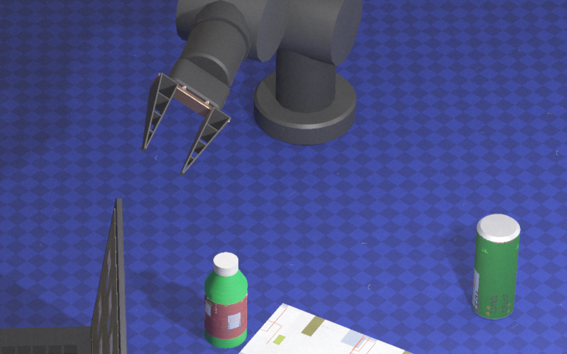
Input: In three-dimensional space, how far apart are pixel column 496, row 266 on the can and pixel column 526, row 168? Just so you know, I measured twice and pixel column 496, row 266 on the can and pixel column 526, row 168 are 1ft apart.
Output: It's 1ft, as stated.
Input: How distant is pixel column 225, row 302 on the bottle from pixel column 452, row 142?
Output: I get 1.6ft.
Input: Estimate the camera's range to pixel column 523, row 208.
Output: The depth is 12.9ft.
